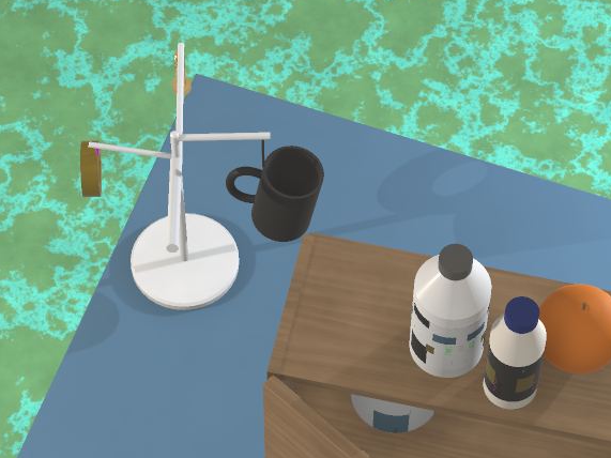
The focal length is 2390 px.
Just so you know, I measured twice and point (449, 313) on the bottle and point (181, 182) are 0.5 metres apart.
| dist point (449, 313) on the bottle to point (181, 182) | 0.5 metres |
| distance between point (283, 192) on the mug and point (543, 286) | 0.5 metres |
